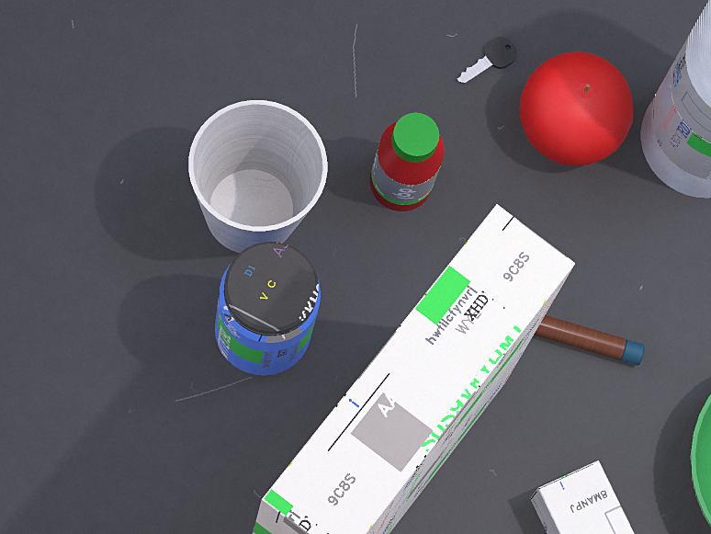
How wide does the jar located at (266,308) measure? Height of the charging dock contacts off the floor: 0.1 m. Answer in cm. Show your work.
Distance from the camera ≈ 161.8 cm
Opposite edges: (219, 296), (314, 320)
Size in pixels = √((314 − 219)² + (320 − 296)²) = 98 px
Focal length ≈ 2570 px
Real size = distance from the camera × size in pixels ÷ focal length = 161.8 × 98 ÷ 2570 = 6.2 cm
